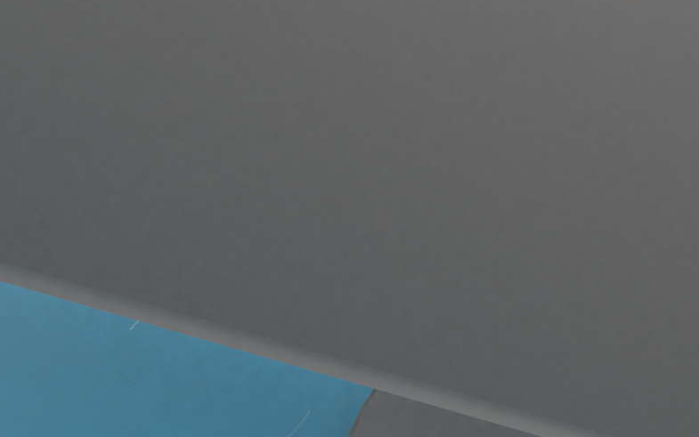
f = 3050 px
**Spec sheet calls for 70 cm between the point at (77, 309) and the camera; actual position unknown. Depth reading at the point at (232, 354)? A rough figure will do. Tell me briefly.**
Close to 89 cm.

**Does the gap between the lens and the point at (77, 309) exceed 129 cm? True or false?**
False.

